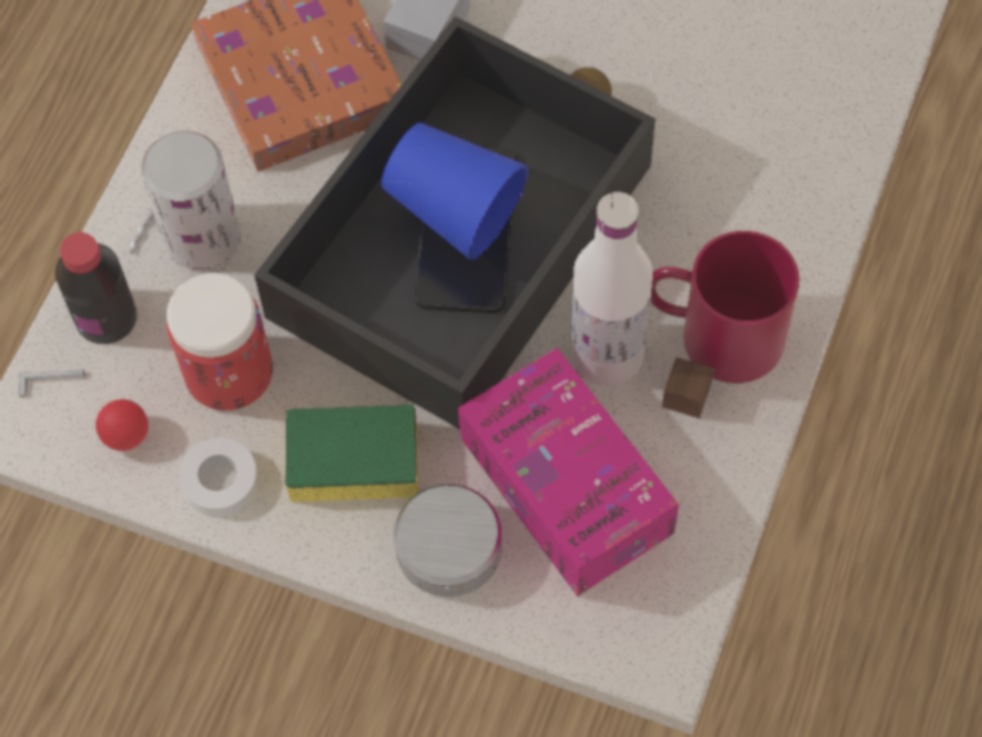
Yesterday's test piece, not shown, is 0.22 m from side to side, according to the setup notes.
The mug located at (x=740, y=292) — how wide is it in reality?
Approximately 0.11 m.
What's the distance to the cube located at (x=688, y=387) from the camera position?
Approximately 1.65 m.
